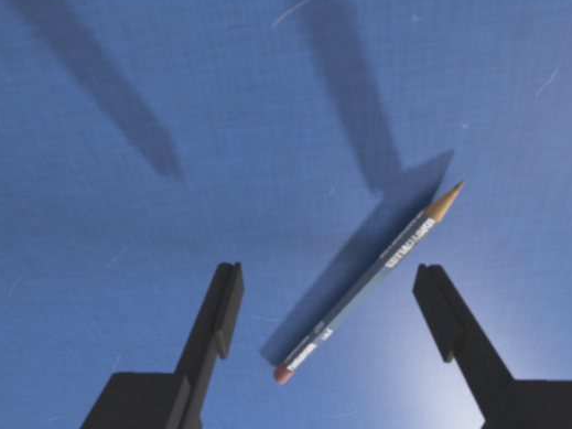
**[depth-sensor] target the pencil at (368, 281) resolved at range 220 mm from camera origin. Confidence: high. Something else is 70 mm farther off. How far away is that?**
It works out to 290 mm.

